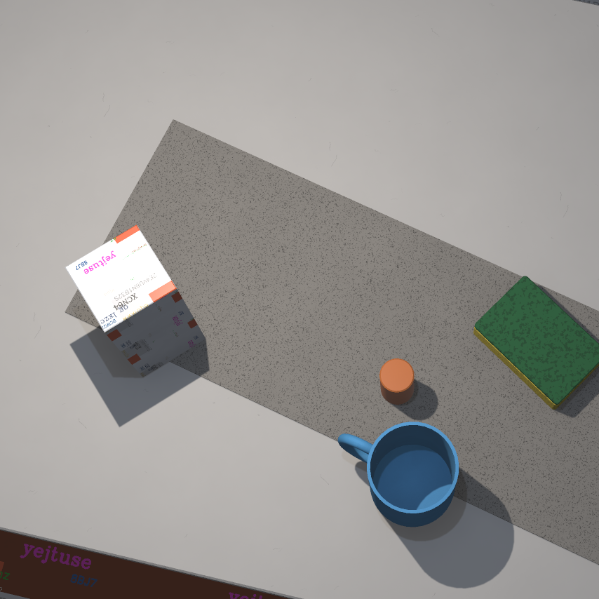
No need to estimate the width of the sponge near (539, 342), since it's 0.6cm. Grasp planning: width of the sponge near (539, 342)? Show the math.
0.6cm can't be right, so I'll go by the picture.
Depth ≈ 136.1 cm
Opposite edges: (512, 370), (566, 313)
Span in the image = √((566 - 512)² + (370 - 313)²) = 79 px
Focal length ≈ 1390 px
Physical span = depth × span in the image / focal length = 136.1 × 79 / 1390 = 7.7 cm
